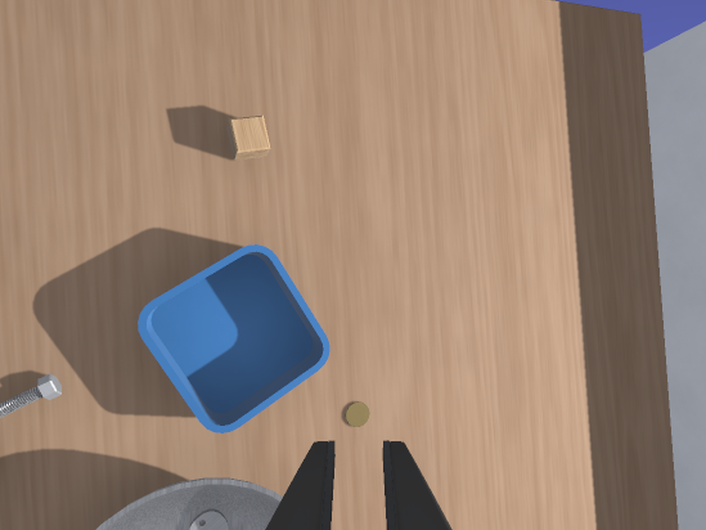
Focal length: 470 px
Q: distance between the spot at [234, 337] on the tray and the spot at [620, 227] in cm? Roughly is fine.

approximately 36 cm

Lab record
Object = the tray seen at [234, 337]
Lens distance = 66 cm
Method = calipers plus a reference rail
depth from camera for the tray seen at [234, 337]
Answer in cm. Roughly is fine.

66 cm

